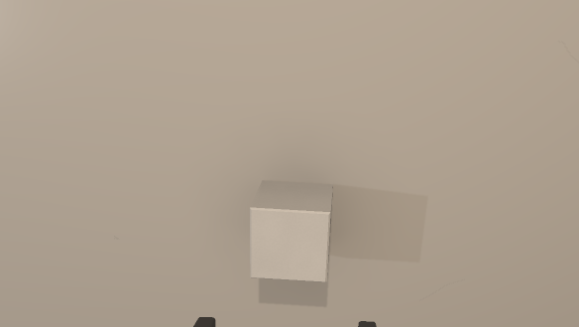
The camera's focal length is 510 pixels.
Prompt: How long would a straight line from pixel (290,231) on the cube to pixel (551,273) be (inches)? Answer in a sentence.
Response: The straight-line distance between pixel (290,231) on the cube and pixel (551,273) is 5.4in.

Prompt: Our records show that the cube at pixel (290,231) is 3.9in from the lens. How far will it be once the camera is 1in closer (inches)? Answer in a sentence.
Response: It works out to 2.9in.

